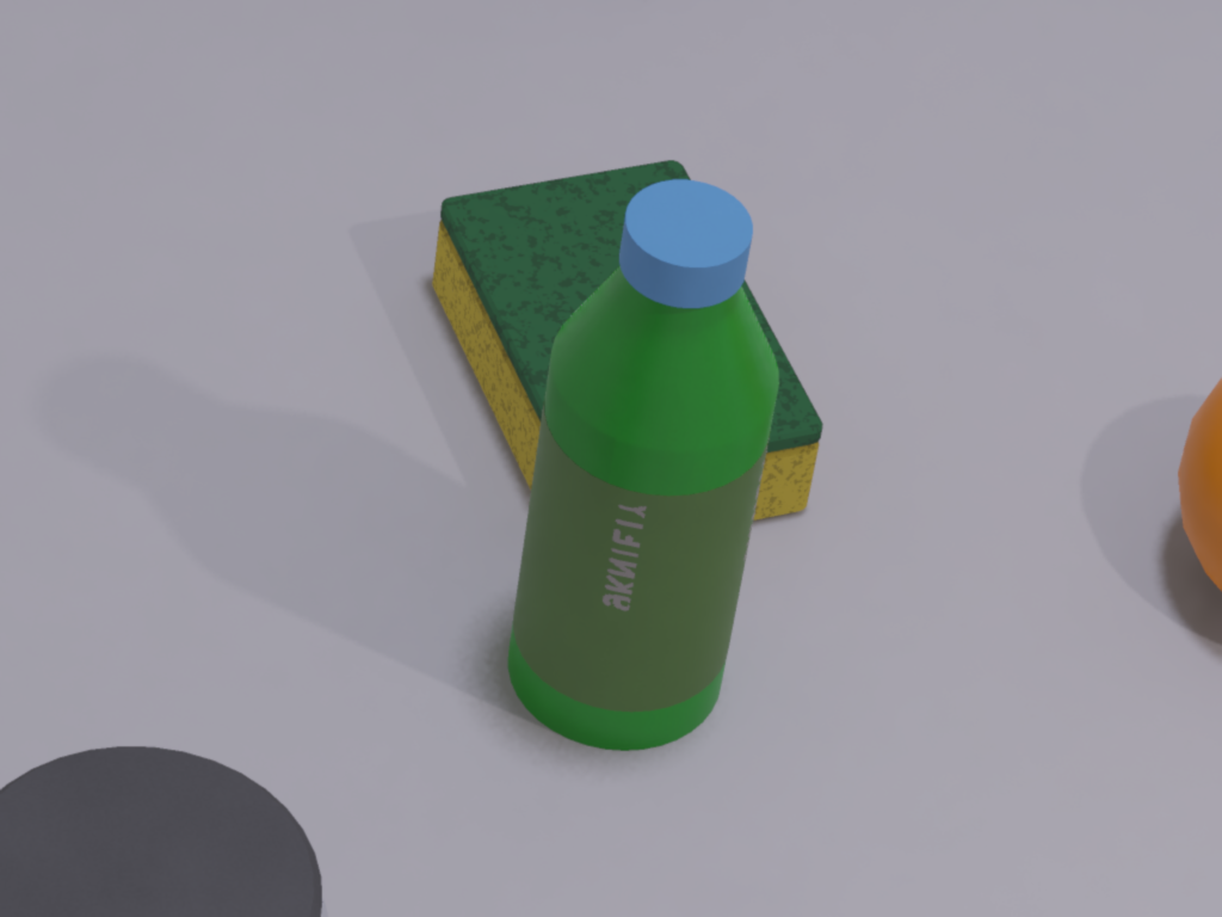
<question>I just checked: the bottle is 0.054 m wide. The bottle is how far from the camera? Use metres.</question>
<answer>roughly 1.135 m</answer>
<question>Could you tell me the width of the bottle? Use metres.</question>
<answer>0.054 m</answer>
